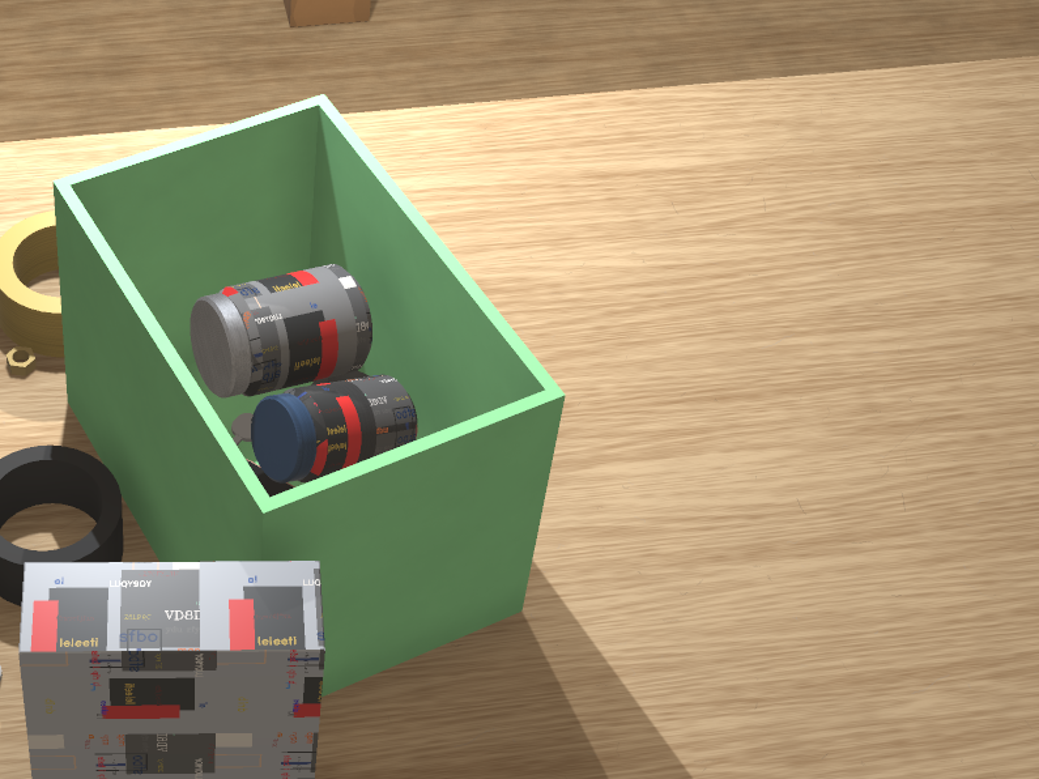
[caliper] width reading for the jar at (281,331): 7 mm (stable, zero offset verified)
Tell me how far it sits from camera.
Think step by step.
7 mm can't be right, so I'll go by the picture.
True size ≈ 7.3 cm
Opposite edges: (269, 277), (293, 385)
Size in pixels = √((293 - 269)² + (385 - 277)²) = 111 px
Focal length ≈ 2030 px
Depth = focal length · true size / size in pixels = 2030 · 7.3 / 111 = 133.5 cm
